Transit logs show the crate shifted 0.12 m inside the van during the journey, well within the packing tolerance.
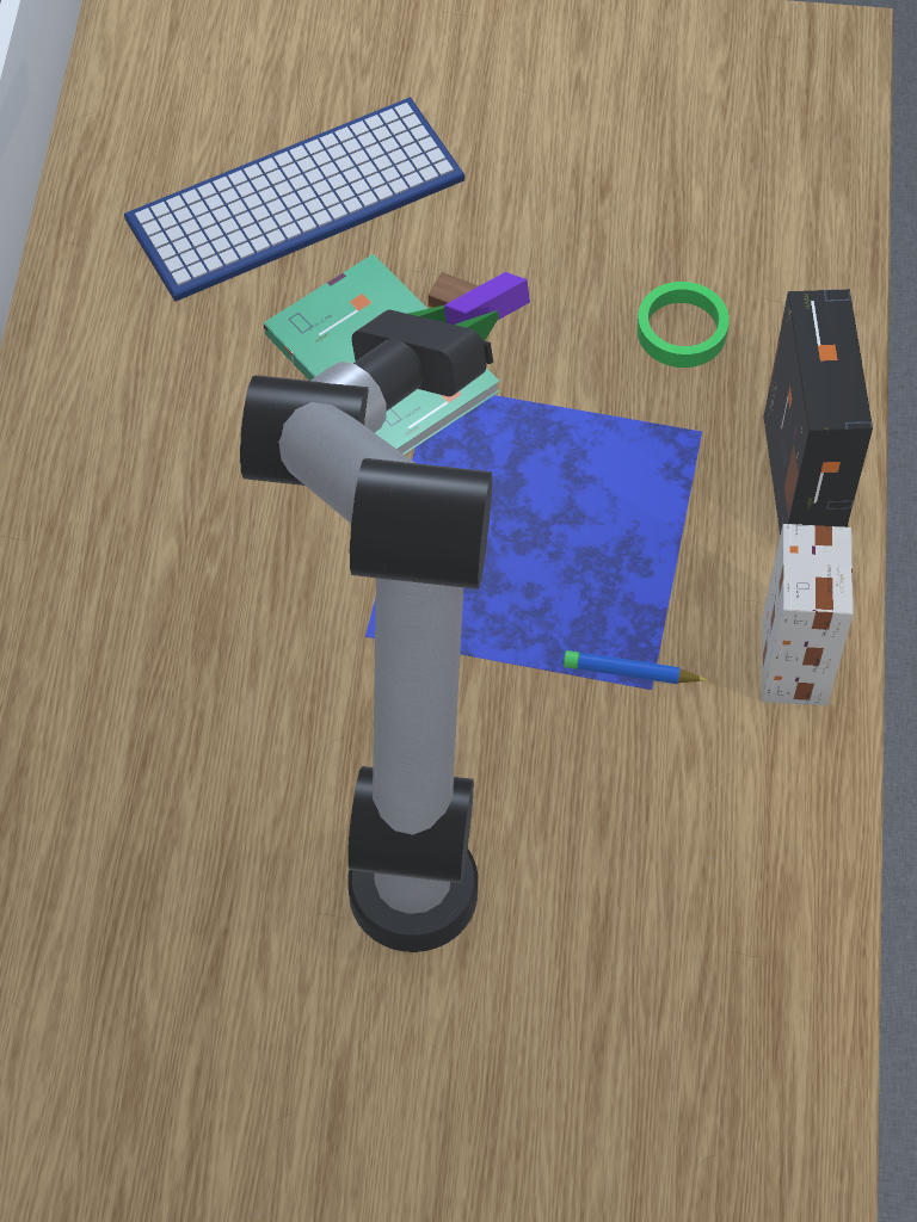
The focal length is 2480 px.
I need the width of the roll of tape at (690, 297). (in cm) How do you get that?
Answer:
Depth ~ 264.5 cm
Opposite edges: (637, 318), (726, 330)
Size in pixels = sqrt((726 - 637)**2 + (330 - 318)**2) = 90 px
Actual size = depth * size in pixels / focal length = 264.5 * 90 / 2480 = 9.6 cm
